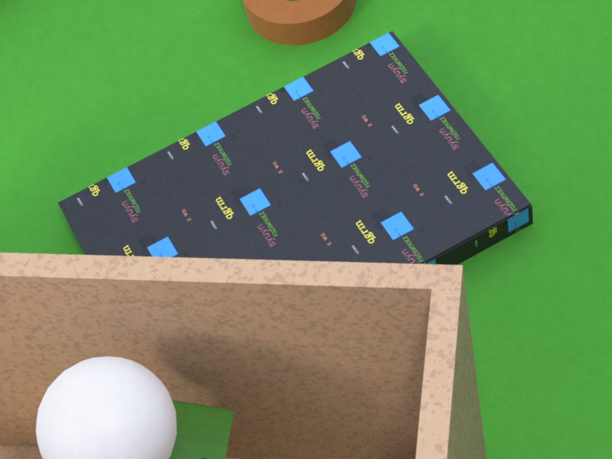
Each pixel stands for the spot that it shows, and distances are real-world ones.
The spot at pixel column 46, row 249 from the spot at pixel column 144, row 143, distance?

Going straight from the spot at pixel column 46, row 249 to the spot at pixel column 144, row 143 covers 8.5 centimeters.

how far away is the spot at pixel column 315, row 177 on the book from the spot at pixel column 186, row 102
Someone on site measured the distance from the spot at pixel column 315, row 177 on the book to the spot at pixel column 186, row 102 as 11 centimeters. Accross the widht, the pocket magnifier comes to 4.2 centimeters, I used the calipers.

The 3D distance between the spot at pixel column 315, row 177 on the book and the spot at pixel column 186, row 102 comes to 11 centimeters.

